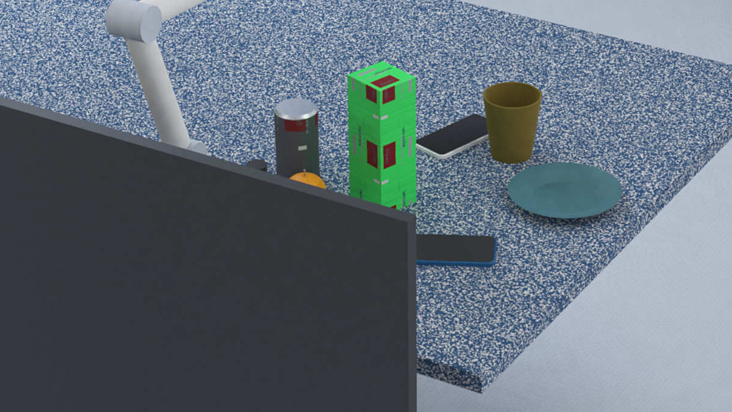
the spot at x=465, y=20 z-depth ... 4.01 m
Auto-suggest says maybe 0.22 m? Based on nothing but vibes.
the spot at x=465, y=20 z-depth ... 4.01 m
